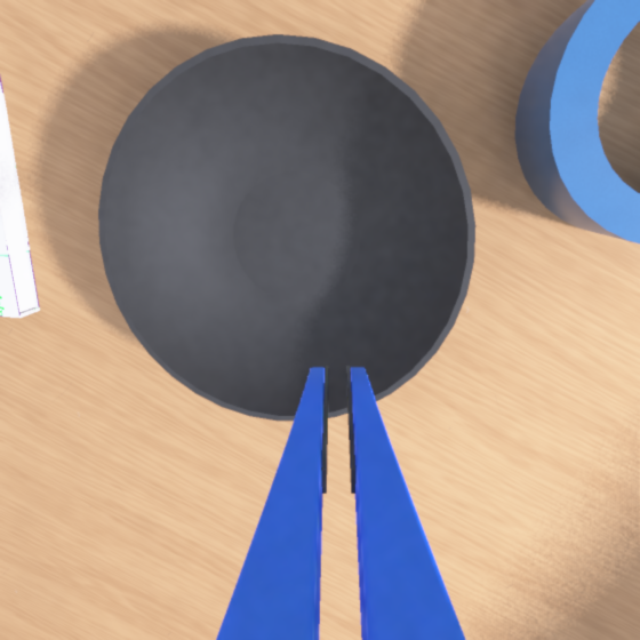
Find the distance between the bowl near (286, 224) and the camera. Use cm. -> 24.1 centimeters
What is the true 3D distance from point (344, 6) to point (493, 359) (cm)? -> 19.1 centimeters
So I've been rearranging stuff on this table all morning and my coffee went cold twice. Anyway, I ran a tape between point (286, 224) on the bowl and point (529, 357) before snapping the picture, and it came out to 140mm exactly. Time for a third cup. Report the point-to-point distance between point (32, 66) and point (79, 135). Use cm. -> 3.7 centimeters
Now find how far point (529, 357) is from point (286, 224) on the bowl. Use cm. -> 14 centimeters
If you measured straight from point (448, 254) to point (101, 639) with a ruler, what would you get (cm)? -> 36.8 centimeters
